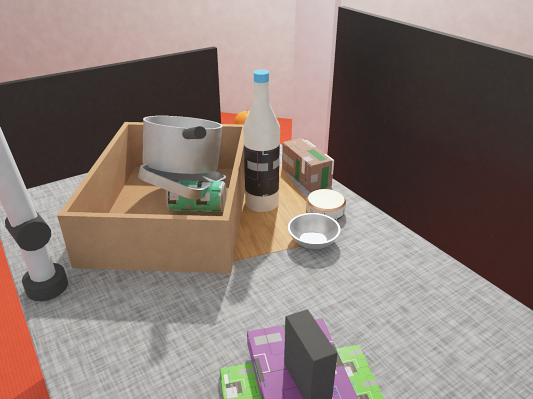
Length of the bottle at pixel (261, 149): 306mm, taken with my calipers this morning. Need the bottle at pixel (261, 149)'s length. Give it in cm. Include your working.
Actual size ~ 30.6 cm (from the question)
So the length is 30.6 cm.
